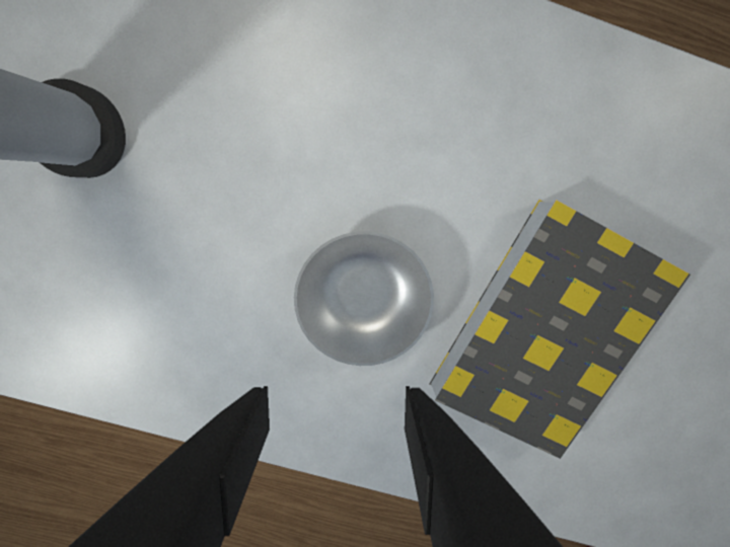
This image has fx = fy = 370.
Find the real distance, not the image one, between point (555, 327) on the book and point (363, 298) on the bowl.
20.3 centimetres
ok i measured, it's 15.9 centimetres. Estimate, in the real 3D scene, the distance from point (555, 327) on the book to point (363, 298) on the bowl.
15.9 centimetres
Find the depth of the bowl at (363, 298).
31.9 centimetres
